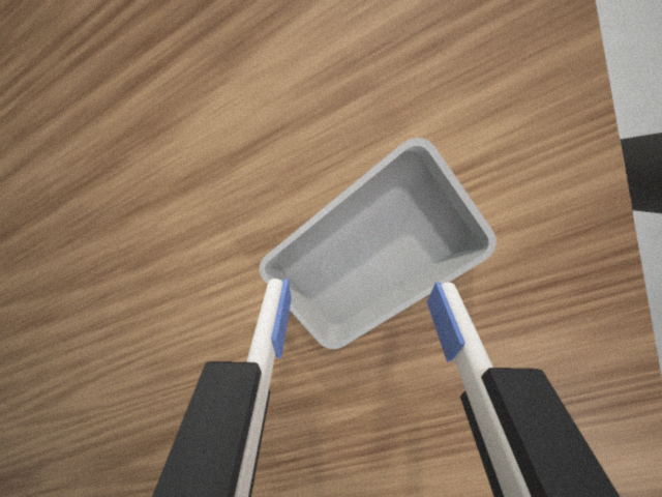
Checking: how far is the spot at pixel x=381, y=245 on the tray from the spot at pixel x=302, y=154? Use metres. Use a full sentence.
From the spot at pixel x=381, y=245 on the tray to the spot at pixel x=302, y=154 it is 0.087 m.

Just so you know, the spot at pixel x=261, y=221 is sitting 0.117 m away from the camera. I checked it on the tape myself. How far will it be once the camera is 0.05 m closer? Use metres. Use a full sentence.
That comes to 0.067 m.

